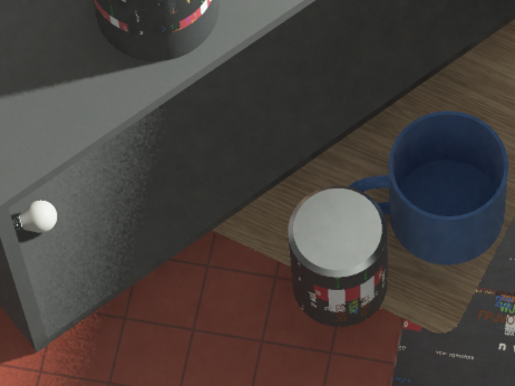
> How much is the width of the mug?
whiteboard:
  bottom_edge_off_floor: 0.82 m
0.11 m
